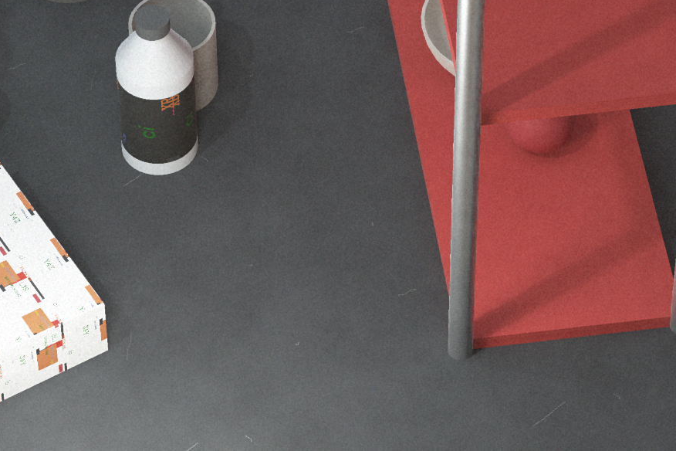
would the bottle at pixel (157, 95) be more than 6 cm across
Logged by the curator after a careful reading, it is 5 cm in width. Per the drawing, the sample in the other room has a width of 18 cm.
No.
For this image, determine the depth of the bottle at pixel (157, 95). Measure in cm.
242 cm from the camera.
